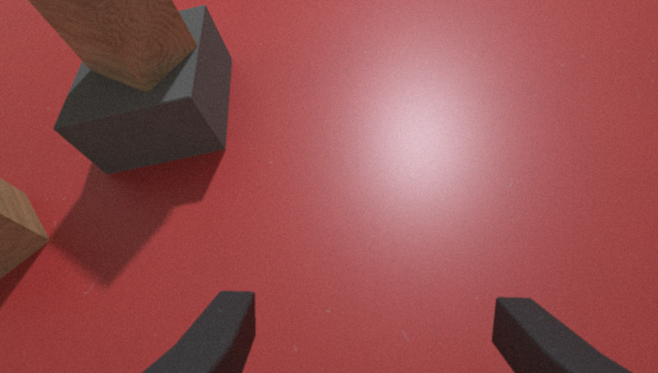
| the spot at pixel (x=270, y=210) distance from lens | 8.3 in |
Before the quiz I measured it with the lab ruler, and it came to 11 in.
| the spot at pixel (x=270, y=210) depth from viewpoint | 11 in |
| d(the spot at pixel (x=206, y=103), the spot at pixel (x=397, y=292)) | 7.9 in |
